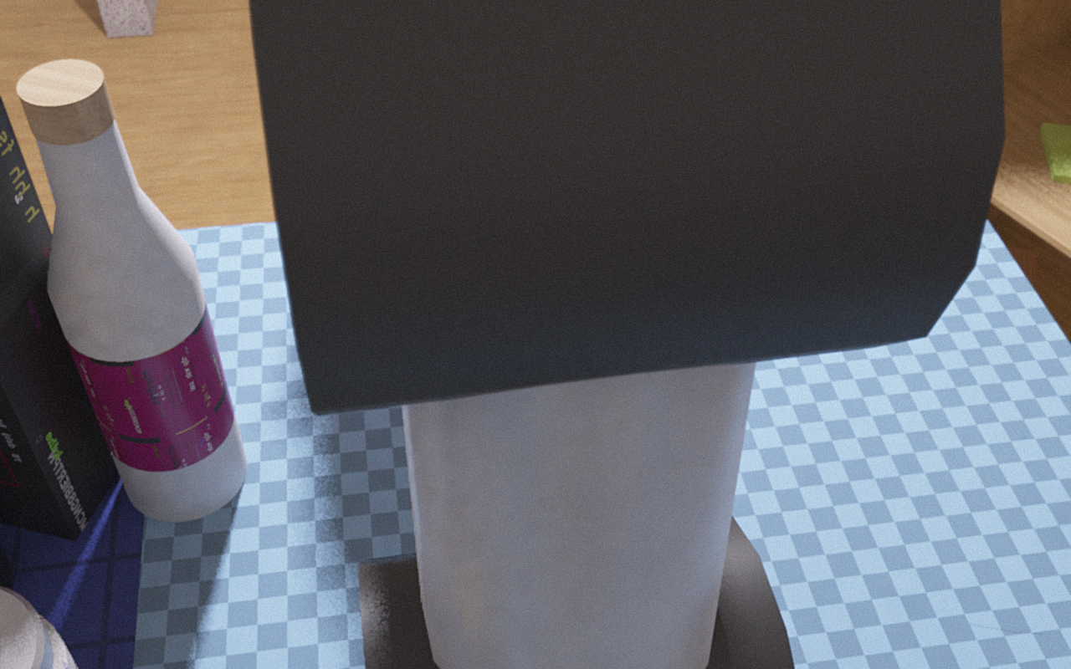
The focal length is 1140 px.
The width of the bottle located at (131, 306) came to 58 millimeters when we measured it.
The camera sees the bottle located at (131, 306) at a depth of 454 millimeters.
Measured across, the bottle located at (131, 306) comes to 58 millimeters.
